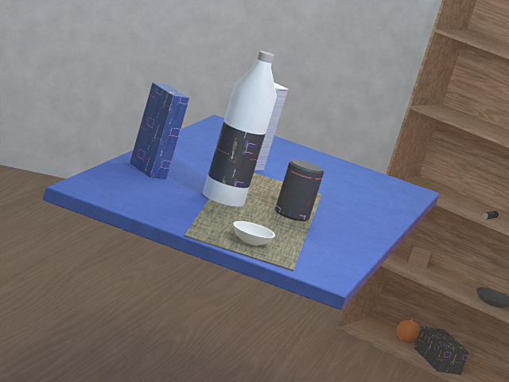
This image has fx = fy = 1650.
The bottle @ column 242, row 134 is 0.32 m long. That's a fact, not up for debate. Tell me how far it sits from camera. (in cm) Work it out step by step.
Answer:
True span = 32.0 cm (from the question)
Opposite edges: (222, 203), (267, 51)
Apparent span = sqrt((267 - 222)^2 + (203 - 51)^2) = 159 px
Depth = focal length * true span / apparent span = 1650 * 32.0 / 159 = 332.1 cm
